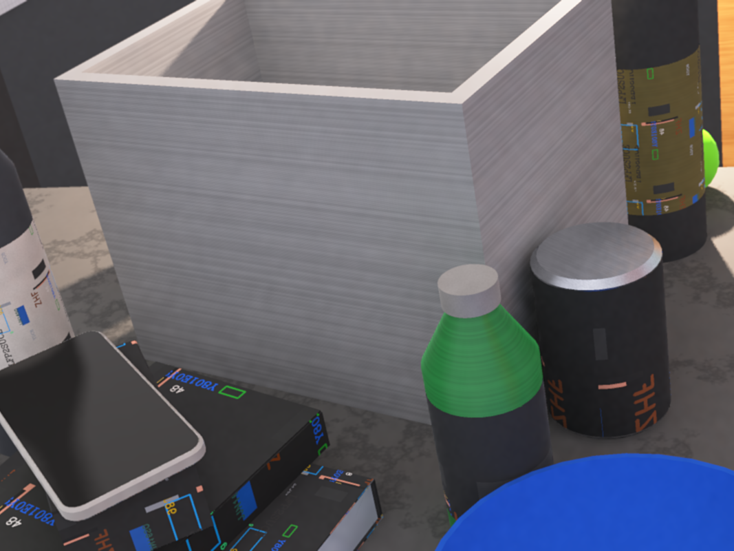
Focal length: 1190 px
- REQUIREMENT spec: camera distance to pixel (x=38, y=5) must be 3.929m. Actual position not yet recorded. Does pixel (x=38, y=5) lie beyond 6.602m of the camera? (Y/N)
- N
